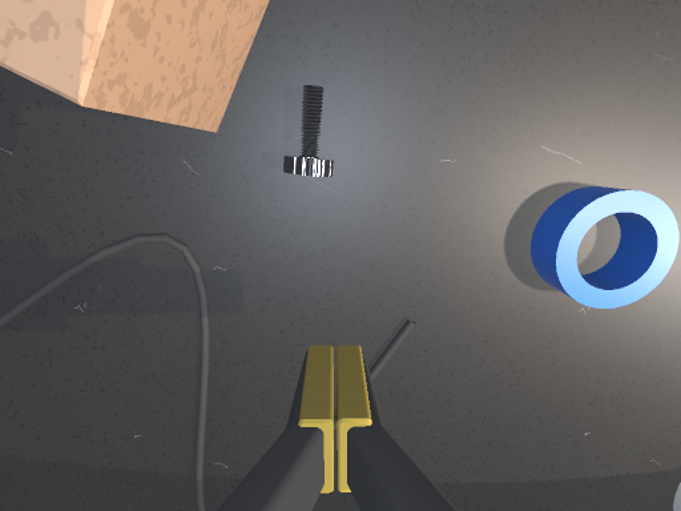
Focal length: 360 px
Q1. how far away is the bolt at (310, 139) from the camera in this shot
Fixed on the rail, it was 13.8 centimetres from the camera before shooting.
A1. 13.8 centimetres.

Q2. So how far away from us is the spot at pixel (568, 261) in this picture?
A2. 14.7 centimetres.

